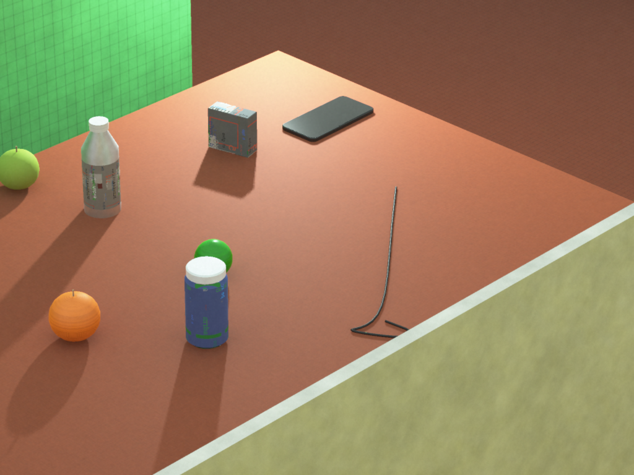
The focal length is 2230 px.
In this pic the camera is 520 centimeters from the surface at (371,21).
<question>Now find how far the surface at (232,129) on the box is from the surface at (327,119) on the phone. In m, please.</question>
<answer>0.18 m</answer>
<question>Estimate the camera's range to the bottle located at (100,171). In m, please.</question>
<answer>3.18 m</answer>
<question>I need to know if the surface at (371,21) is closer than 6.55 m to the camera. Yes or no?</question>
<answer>yes</answer>
